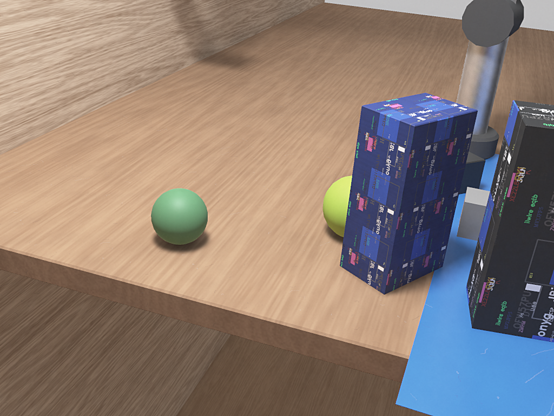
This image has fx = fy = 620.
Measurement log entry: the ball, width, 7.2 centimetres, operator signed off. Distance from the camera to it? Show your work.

Real span ≈ 7.2 cm (your figure)
Edge pixels: (151, 216), (207, 216)
Span in pixels = 207 - 151 = 56 px
Distance from the camera = focal length * real span / span in pixels = 620 * 7.2 / 56 = 79.7 cm
